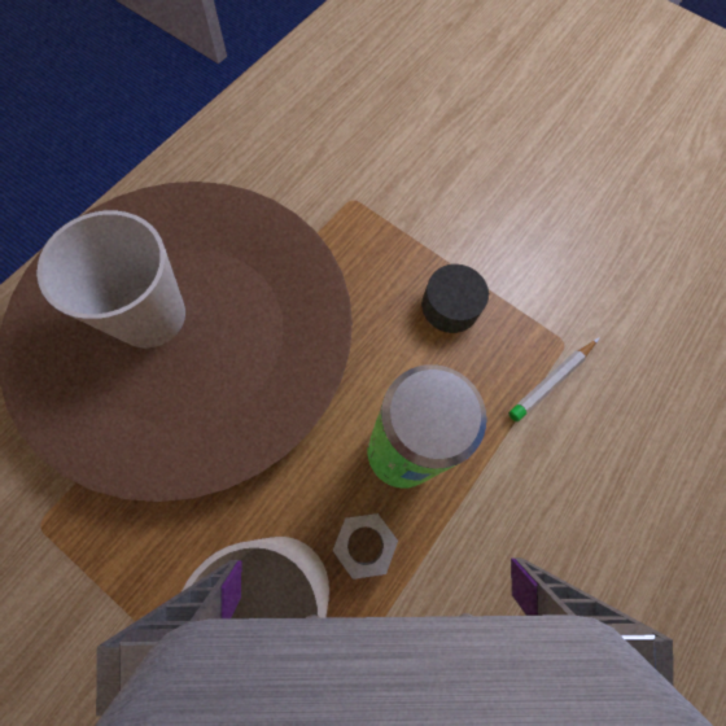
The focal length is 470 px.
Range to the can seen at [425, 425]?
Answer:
0.23 m
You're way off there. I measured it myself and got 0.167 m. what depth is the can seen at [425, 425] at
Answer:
0.167 m
